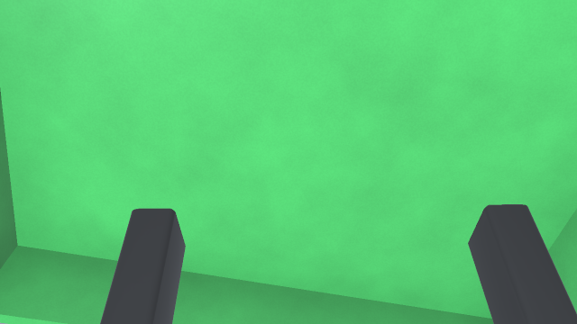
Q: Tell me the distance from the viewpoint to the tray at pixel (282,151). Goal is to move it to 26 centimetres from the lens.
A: Depth: 23.5 centimetres.
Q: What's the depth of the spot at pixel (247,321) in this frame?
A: Its depth is about 25.7 centimetres.
